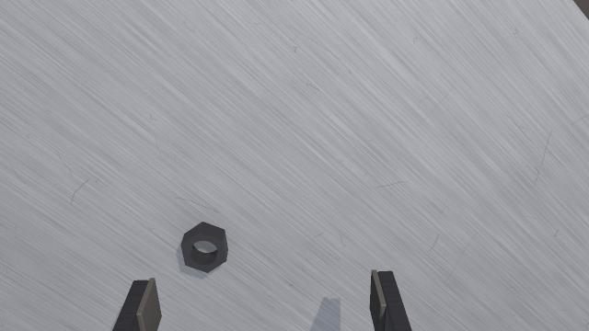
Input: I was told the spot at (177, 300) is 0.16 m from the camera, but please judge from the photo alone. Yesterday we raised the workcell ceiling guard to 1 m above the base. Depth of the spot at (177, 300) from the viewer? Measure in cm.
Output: 20.8 cm
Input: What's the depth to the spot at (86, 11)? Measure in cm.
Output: 16.2 cm
